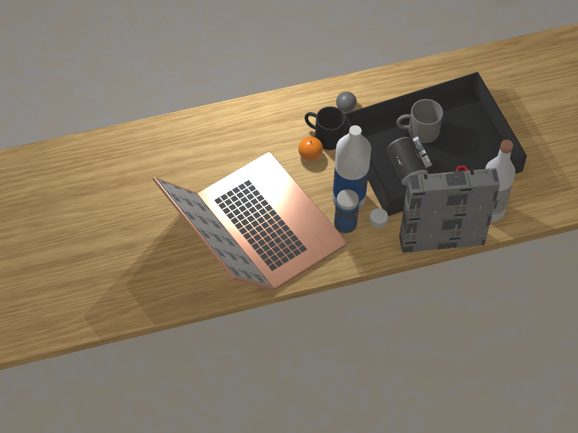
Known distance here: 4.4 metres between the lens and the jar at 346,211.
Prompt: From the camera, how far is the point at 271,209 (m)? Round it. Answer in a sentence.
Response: Along the camera's viewing axis, the point at 271,209 is 4.5 metres out.

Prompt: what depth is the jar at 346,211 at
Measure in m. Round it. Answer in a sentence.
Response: The z-distance from the camera to the jar at 346,211 is 4.4 metres.

